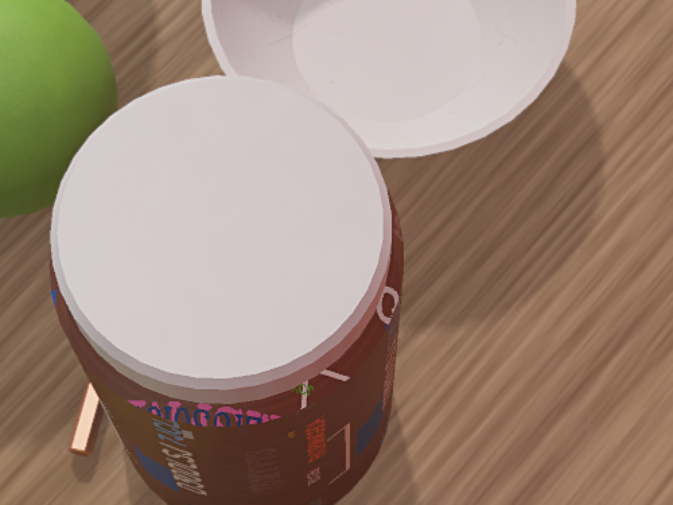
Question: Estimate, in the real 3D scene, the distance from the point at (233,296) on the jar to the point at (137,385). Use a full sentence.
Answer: A straight line from the point at (233,296) on the jar to the point at (137,385) would be 3.2 cm long.

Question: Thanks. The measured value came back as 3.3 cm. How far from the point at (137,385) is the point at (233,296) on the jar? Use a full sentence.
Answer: Taking depth into account, the point at (233,296) on the jar and the point at (137,385) are 3.3 cm apart.

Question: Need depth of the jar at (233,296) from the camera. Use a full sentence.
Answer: The camera is separated from the jar at (233,296) by 35.7 cm.

